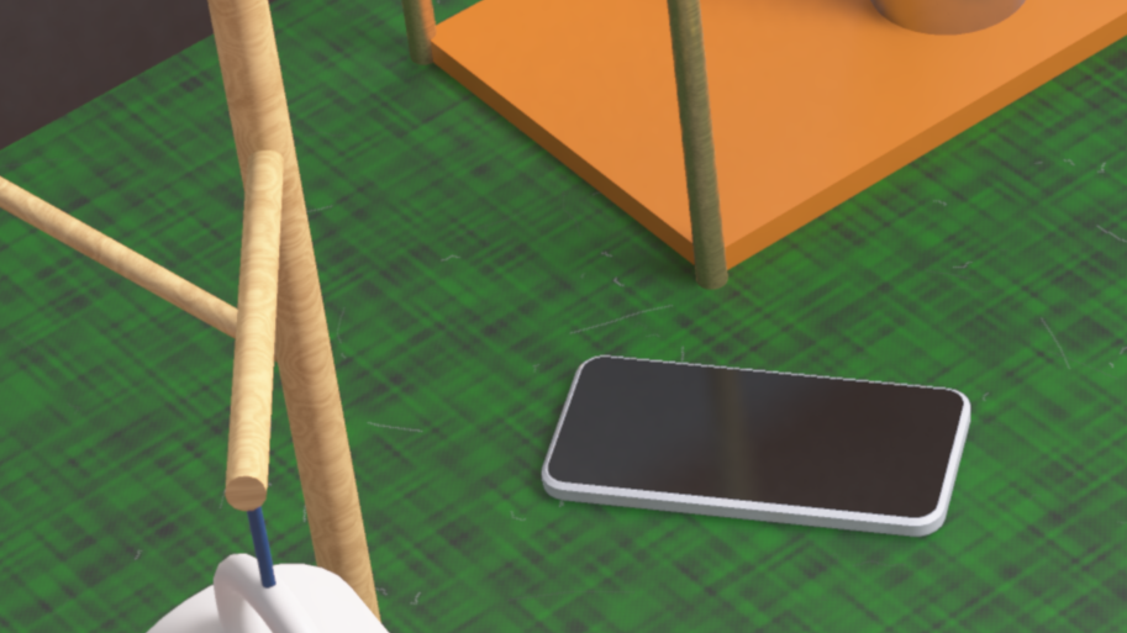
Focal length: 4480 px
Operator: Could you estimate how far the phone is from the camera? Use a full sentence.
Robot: The camera sees the phone at a depth of 155 centimetres.
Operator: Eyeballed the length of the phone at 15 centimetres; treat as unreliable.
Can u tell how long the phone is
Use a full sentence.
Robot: The overall length of the phone works out to 14 centimetres.
